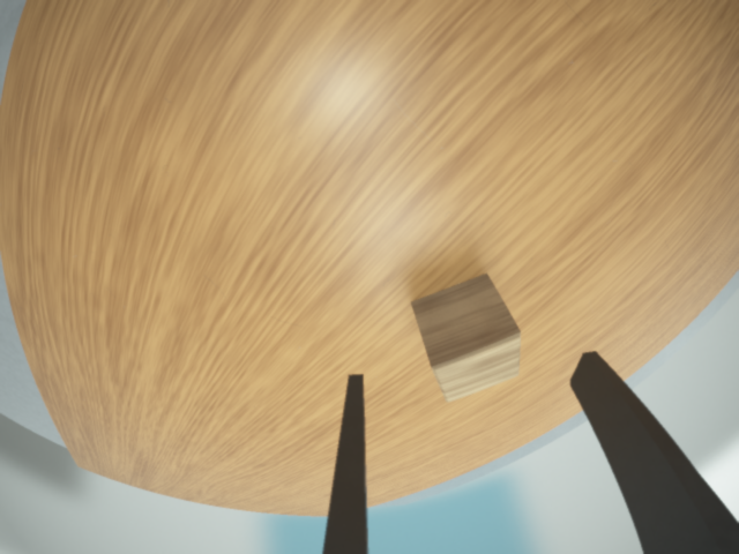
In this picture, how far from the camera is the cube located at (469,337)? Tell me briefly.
5.5 in.
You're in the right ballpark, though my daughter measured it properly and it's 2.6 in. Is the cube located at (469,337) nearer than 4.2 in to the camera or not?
Yes.
